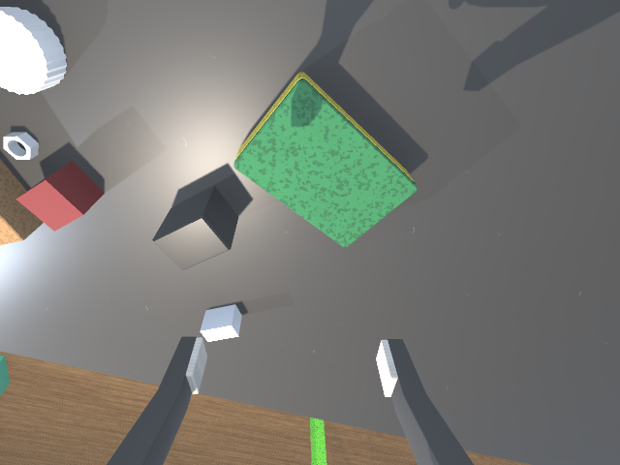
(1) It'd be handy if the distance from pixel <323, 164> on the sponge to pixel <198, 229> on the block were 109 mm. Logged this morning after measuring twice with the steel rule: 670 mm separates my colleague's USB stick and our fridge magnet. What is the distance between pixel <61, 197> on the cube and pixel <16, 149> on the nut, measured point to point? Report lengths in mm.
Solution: about 50 millimeters
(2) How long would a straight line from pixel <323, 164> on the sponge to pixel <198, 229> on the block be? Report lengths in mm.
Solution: about 89 millimeters
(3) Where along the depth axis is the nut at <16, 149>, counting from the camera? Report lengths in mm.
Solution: about 200 millimeters
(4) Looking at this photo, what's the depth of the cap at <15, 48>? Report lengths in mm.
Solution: about 155 millimeters
